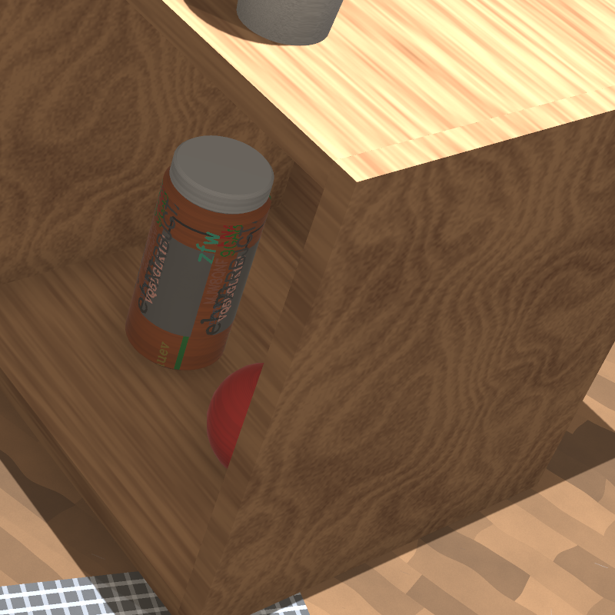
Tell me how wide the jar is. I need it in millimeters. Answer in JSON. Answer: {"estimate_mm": 67}
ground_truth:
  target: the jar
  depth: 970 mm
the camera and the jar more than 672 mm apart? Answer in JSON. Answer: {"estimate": true}
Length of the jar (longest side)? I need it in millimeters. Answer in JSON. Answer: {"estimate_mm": 157}
